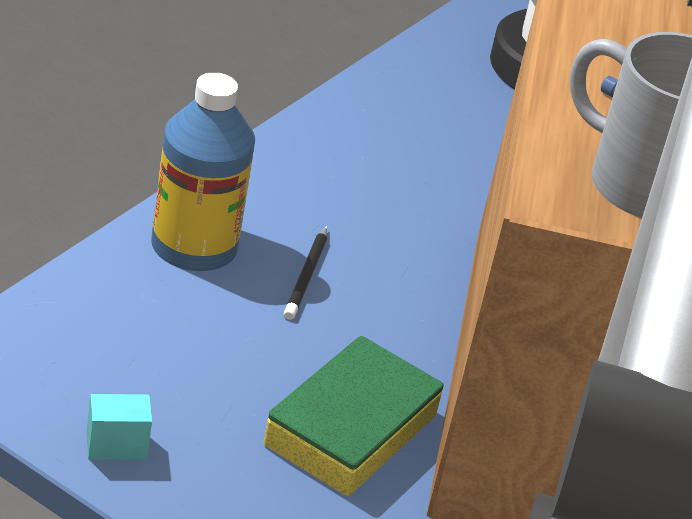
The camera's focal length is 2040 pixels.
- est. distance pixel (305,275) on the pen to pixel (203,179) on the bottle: 12 centimetres.
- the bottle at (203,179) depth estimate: 149 centimetres.
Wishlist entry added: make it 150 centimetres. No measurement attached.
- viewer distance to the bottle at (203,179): 149 centimetres.
